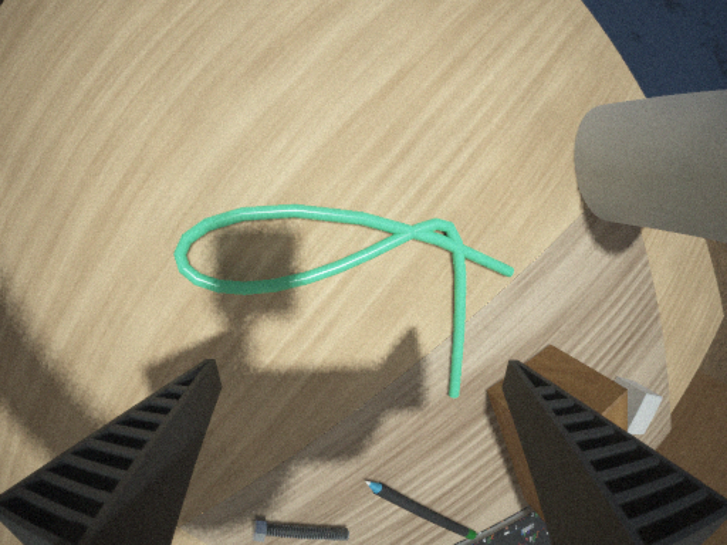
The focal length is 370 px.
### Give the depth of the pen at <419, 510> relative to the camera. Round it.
22 centimeters.

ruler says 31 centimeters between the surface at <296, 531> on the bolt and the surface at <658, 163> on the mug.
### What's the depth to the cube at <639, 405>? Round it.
23 centimeters.

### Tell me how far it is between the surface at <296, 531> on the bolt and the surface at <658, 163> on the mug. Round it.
31 centimeters.

